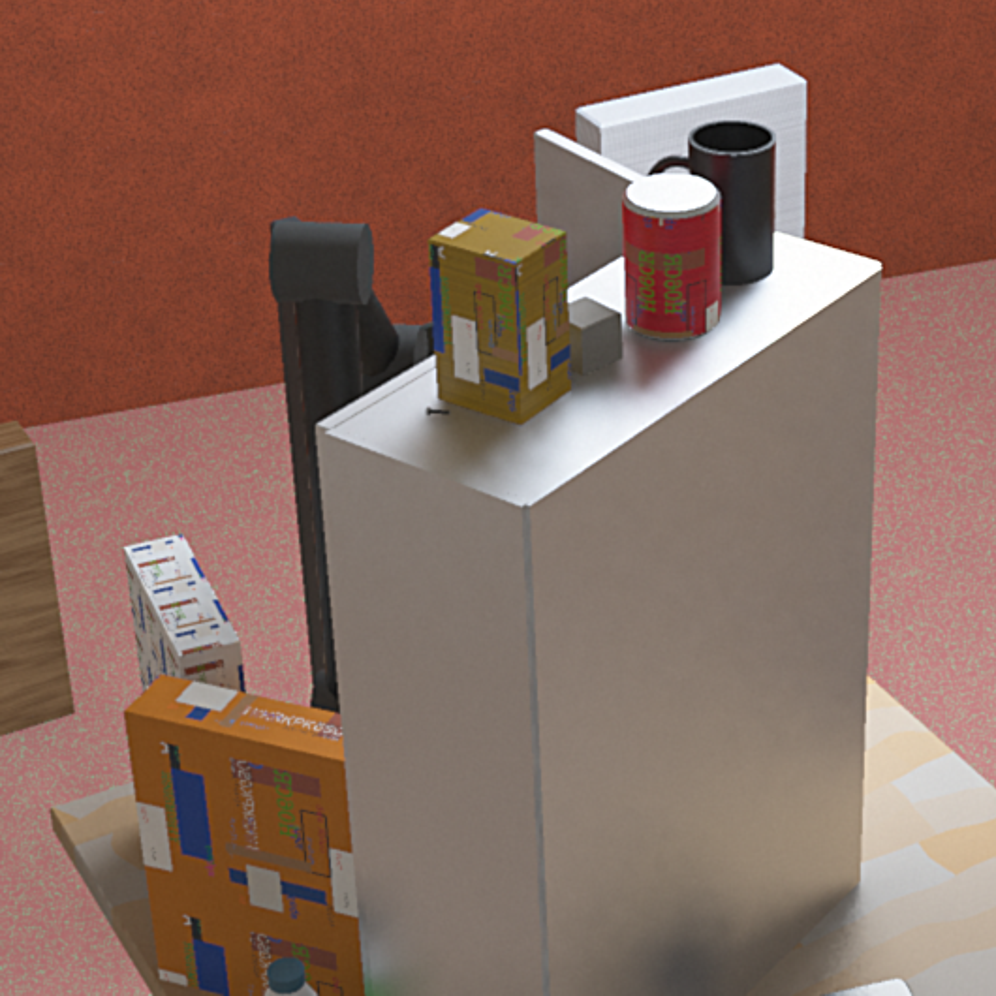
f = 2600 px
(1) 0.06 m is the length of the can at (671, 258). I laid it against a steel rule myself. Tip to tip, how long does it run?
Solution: 0.06 m.
